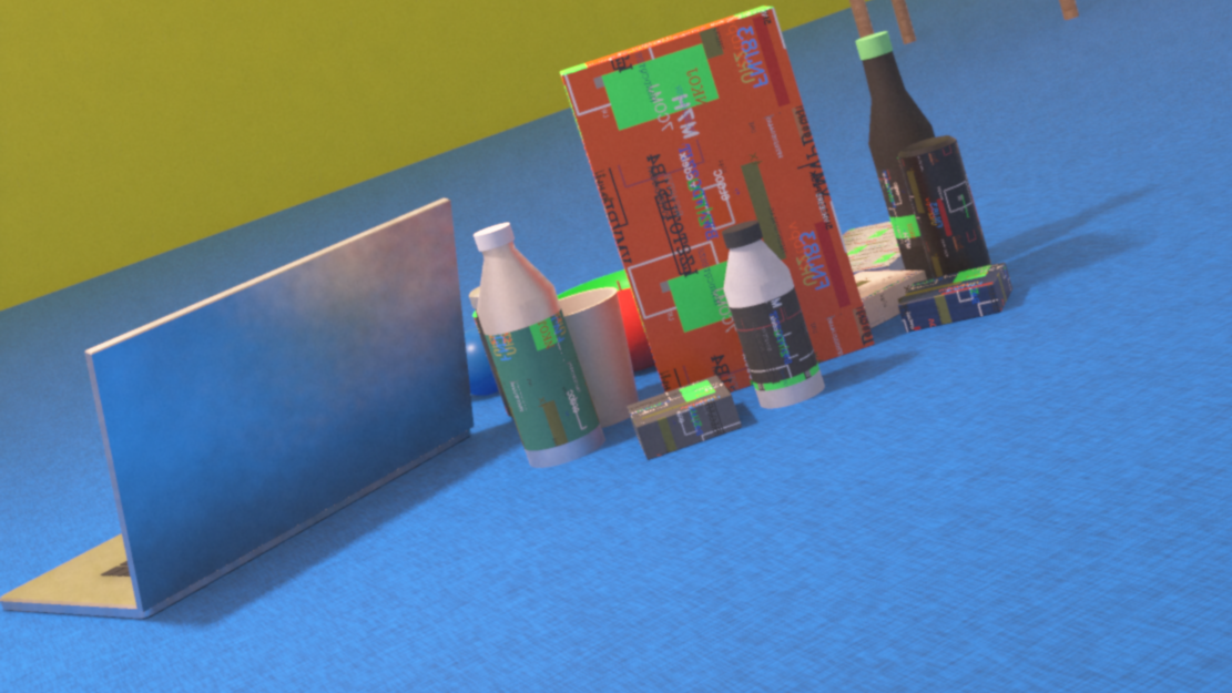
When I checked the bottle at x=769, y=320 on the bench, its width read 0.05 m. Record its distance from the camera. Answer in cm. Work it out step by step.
Real size = 5.0 cm (as stated)
Opposite edges: (735, 323), (799, 303)
Apparent size = sqrt((799 - 735)**2 + (323 - 303)**2) = 67 px
Focal length ~ 1790 px
Distance = focal length * real size / apparent size = 1790 * 5.0 / 67 = 133.6 cm
